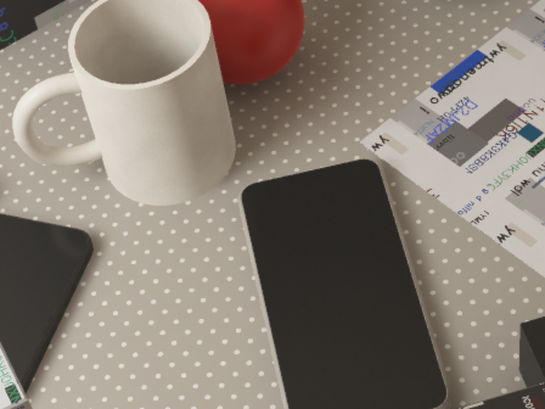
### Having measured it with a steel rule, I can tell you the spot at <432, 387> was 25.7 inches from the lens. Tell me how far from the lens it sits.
25.7 inches

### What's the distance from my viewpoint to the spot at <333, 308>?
27 inches

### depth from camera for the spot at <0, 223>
29.2 inches

